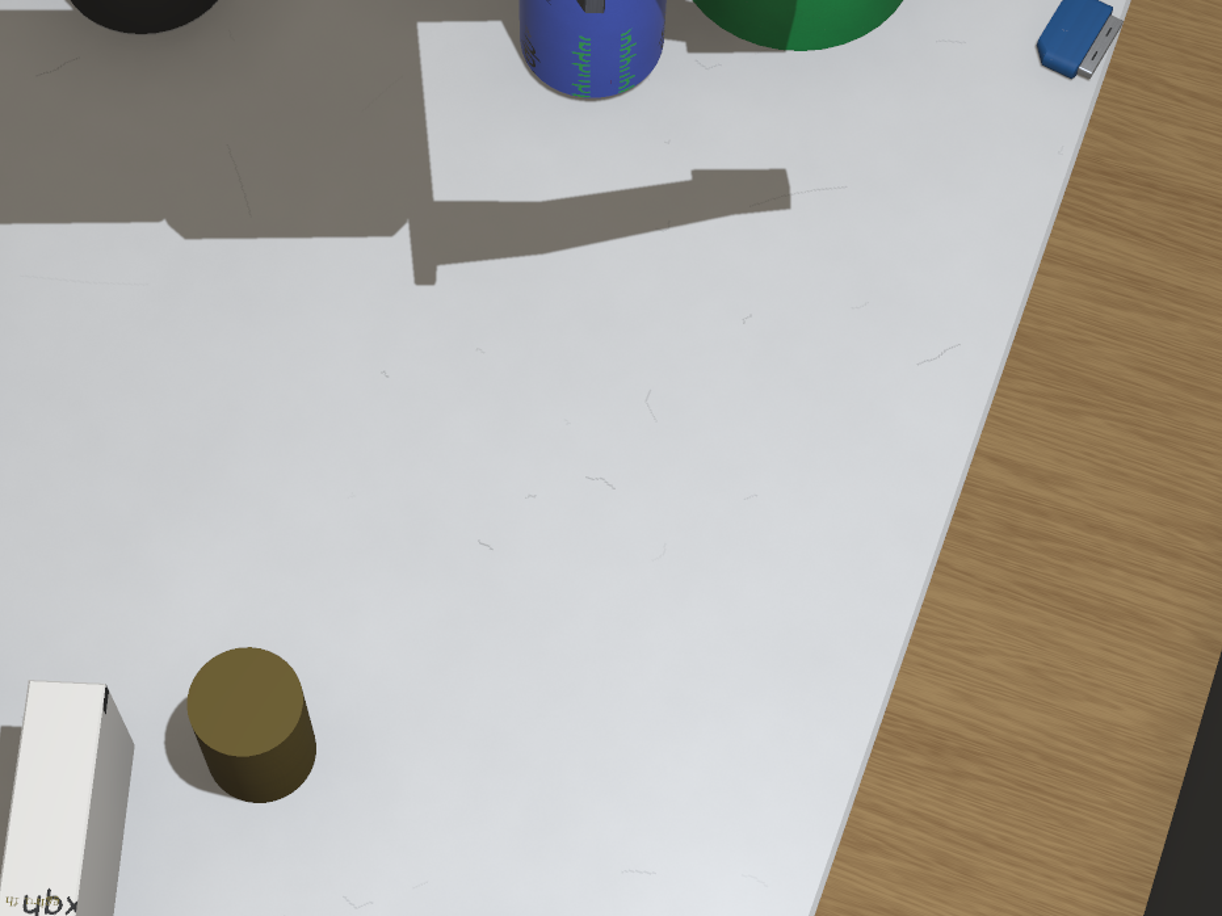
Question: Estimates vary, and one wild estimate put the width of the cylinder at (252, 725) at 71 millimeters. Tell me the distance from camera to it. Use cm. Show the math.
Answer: Physical span ≈ 3.9 cm
Endpoints: (198, 743), (305, 707)
Span in pixels = √((305 − 198)² + (743 − 707)²) = 113 px
Focal length ≈ 2570 px
Distance = focal length × physical span ÷ span in pixels = 2570 × 3.9 ÷ 113 = 88.7 cm
